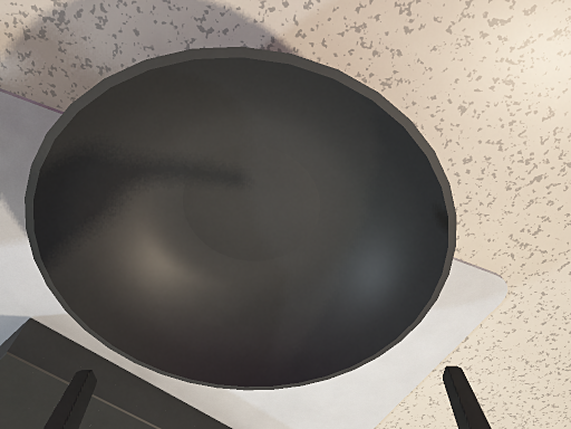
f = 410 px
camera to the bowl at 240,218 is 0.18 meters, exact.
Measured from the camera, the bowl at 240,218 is 0.18 meters away.
